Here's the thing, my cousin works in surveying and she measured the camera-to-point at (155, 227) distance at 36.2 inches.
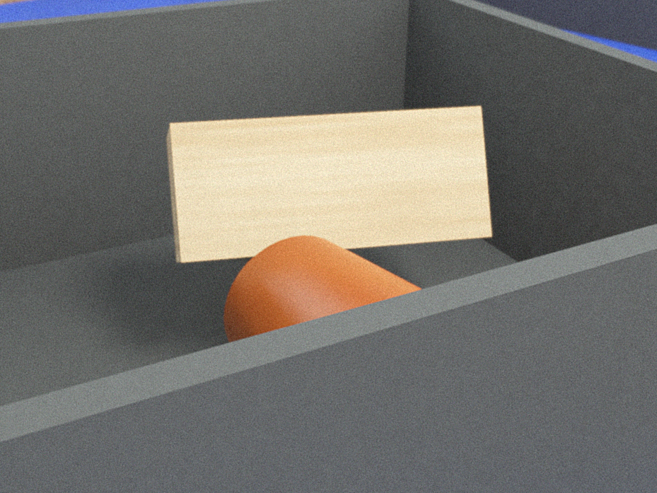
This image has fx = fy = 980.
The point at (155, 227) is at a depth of 36.2 inches.
